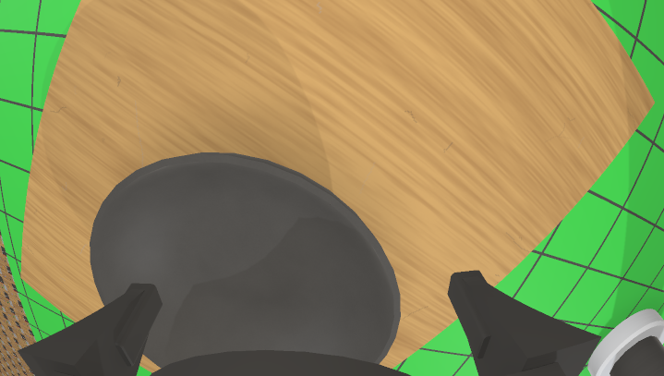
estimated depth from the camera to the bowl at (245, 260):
19.2 cm
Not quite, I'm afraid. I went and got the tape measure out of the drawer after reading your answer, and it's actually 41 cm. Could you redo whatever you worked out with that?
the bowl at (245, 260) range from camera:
41 cm
